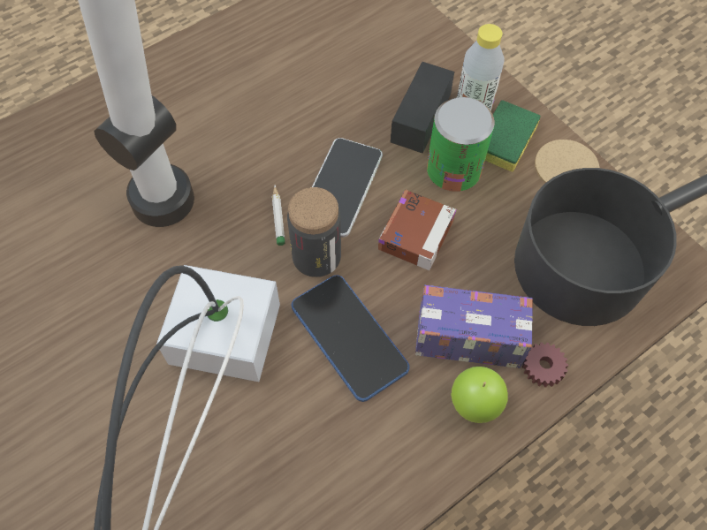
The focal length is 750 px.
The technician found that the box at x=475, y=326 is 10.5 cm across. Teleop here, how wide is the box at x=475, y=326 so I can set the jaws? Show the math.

Real size = 10.5 cm (as stated)
There's nothing to calculate: the width is 10.5 cm.
